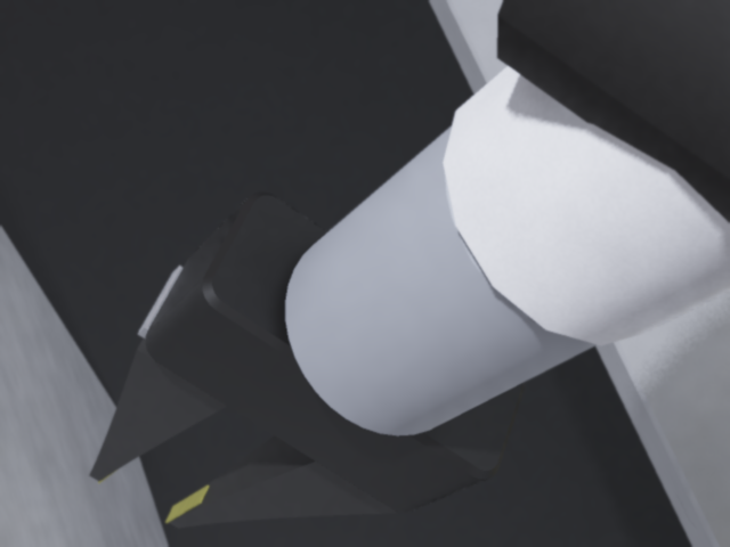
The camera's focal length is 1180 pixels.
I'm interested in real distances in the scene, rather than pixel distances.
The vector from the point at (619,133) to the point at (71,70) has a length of 59.3 in.
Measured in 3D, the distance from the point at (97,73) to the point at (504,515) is 31.2 in.
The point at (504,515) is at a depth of 55 in.
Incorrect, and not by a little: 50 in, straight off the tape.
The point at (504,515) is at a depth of 50 in.
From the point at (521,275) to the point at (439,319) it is 1 in.
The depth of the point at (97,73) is 57.2 in.
